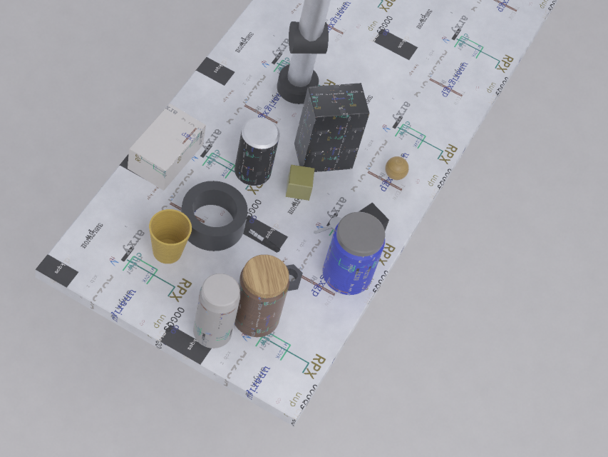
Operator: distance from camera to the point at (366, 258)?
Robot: 2.31 meters
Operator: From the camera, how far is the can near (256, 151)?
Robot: 2.41 meters
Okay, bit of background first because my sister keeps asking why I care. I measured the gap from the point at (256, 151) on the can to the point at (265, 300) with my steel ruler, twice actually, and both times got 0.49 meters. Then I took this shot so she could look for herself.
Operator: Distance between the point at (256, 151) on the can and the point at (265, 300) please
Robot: 0.49 meters
